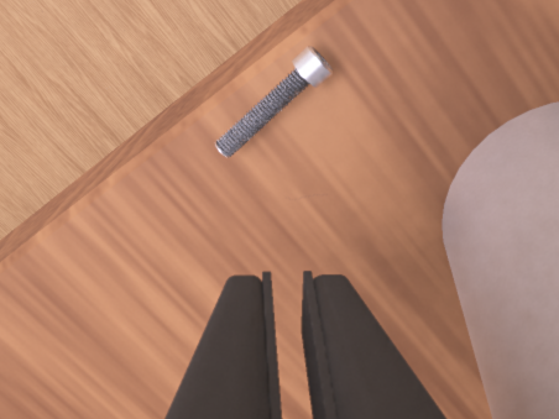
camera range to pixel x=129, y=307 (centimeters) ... 17.1
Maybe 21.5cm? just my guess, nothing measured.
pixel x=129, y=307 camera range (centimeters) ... 17.1
